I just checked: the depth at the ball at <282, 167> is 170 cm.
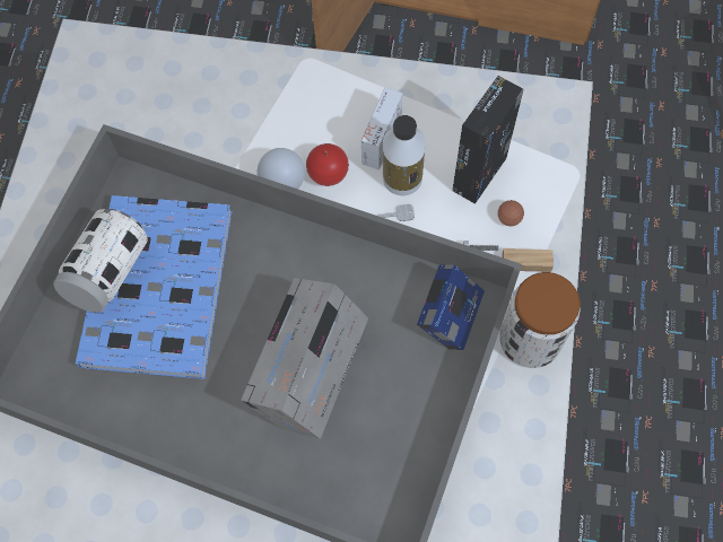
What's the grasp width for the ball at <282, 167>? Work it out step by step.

Depth = 170.0 cm (from the question)
Opposite edges: (261, 158), (304, 172)
Size in the image = √((304 − 261)² + (172 − 158)²) = 45 px
Focal length ≈ 950 px
Physical size = depth × size in the image / focal length = 170.0 × 45 / 950 = 8.1 cm
